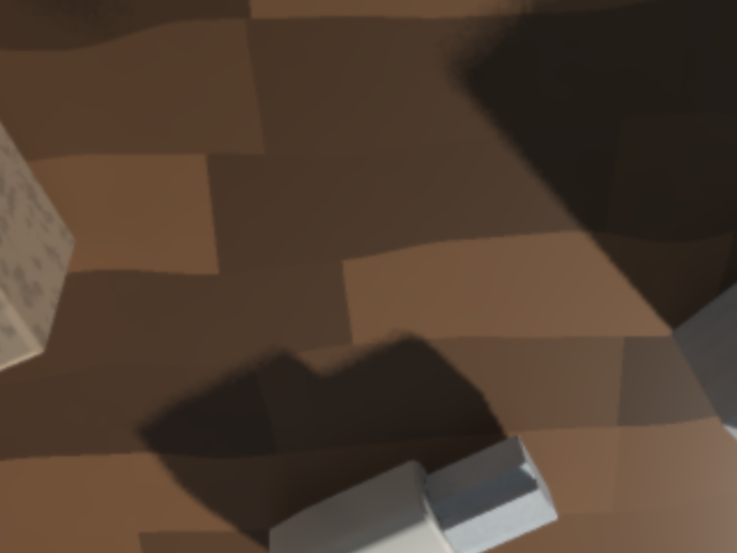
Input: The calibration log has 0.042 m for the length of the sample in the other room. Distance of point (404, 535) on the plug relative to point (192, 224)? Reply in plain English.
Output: That's roughly 0.052 m.
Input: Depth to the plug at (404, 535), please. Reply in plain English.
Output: I'd say 0.164 m.
